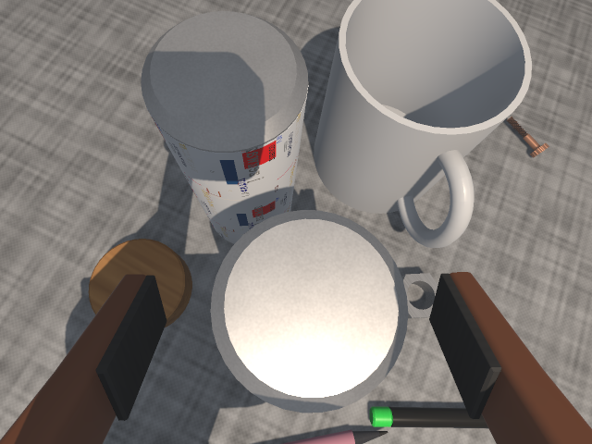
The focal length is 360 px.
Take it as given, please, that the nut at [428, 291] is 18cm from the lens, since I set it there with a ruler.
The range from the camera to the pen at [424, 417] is 16cm.
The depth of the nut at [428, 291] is 18cm.
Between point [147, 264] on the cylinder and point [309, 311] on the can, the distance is 11cm.
